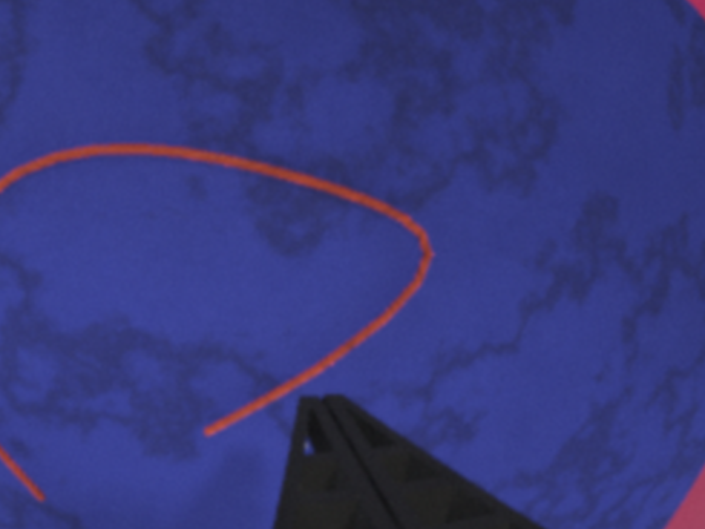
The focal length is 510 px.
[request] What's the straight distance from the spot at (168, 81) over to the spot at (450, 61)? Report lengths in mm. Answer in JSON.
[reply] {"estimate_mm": 99}
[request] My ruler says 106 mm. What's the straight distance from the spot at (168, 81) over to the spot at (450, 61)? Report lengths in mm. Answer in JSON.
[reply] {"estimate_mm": 106}
